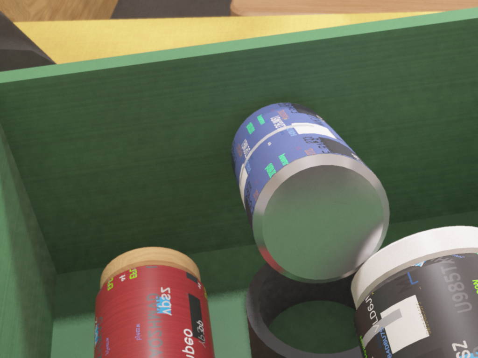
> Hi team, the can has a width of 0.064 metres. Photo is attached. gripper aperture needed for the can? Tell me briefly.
0.064 metres
